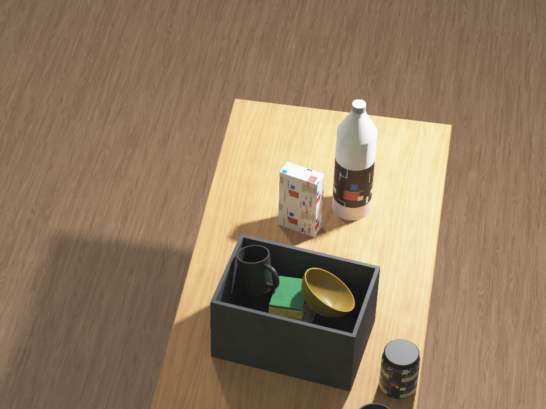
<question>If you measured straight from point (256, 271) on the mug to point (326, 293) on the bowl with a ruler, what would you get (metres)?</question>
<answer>0.16</answer>
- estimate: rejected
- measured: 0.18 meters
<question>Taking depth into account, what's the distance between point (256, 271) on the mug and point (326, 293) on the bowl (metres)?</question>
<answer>0.18</answer>
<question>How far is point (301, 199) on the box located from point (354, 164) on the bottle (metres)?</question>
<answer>0.16</answer>
